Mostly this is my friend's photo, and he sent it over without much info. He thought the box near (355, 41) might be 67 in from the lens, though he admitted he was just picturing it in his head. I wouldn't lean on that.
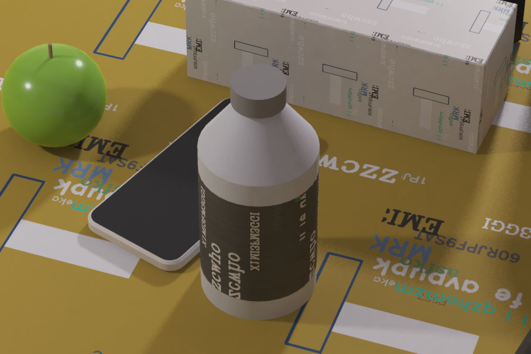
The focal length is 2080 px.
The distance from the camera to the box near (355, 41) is 50 in.
